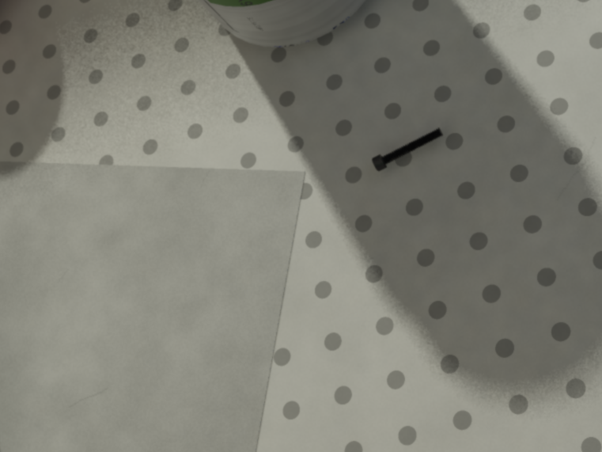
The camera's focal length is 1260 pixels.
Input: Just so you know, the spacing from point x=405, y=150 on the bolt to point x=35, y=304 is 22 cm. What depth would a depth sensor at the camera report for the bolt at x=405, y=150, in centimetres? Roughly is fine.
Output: 63 cm
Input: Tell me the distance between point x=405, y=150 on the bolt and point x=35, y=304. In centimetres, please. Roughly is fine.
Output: 22 cm
